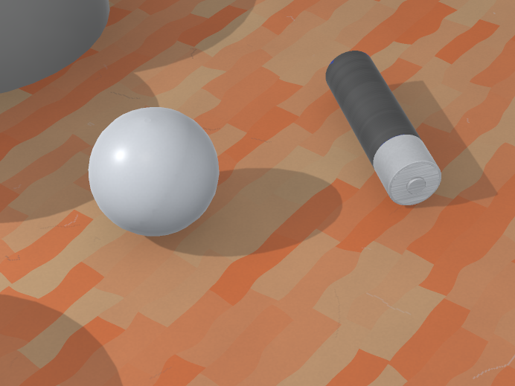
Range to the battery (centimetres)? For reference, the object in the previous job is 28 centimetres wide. 37.7
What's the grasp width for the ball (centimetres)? 3.9
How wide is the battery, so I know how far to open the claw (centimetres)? 1.7
